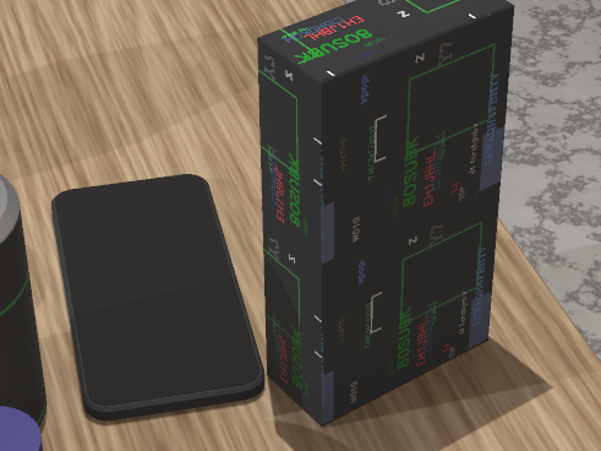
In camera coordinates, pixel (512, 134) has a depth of 82.3 inches.
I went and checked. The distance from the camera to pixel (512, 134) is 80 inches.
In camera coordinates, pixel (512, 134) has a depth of 80 inches.
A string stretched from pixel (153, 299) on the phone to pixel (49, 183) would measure 4.5 inches.
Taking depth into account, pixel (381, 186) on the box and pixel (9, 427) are 7.9 inches apart.
